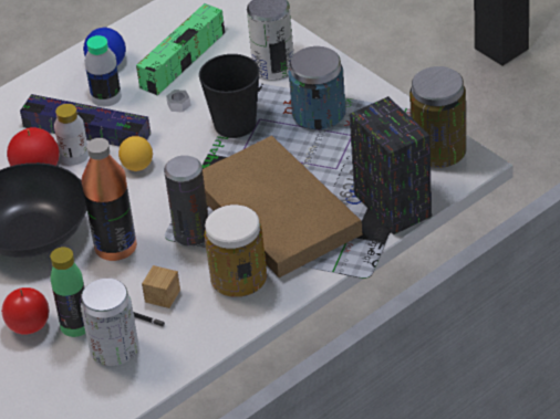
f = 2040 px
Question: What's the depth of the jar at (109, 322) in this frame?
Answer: 8.8 ft

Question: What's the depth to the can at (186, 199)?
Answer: 9.3 ft

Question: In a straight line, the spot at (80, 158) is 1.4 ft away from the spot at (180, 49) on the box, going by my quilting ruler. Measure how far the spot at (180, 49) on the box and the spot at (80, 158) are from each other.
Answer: 1.4 ft

